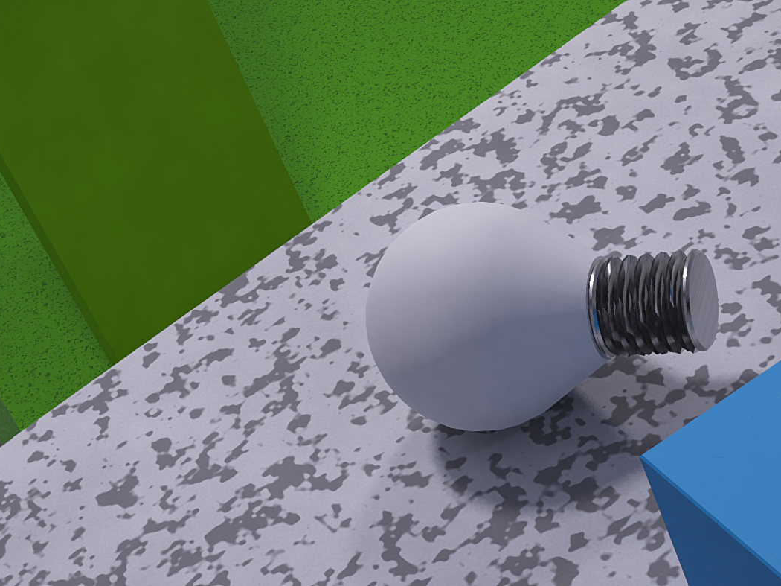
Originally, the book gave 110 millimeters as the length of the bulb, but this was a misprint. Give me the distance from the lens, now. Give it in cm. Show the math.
Physical size ≈ 7.1 cm
Opposite edges: (368, 291), (645, 354)
Size in pixels = sqrt((645 - 368)^2 + (354 - 291)^2) = 284 px
Focal length ≈ 2030 px
Distance = focal length * physical size / size in pixels = 2030 * 7.1 / 284 = 50.8 cm
